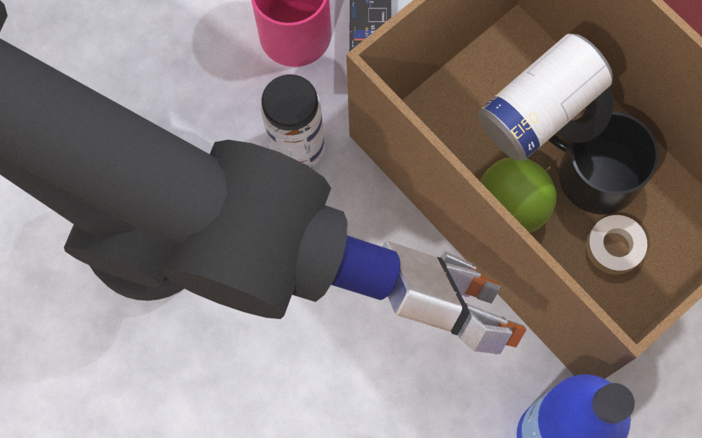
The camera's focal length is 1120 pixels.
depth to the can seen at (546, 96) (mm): 1055
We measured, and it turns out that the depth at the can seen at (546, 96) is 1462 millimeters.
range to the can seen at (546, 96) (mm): 1462
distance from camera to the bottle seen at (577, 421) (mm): 1298
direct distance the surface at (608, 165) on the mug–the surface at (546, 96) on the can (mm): 294
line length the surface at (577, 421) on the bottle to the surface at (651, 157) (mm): 500
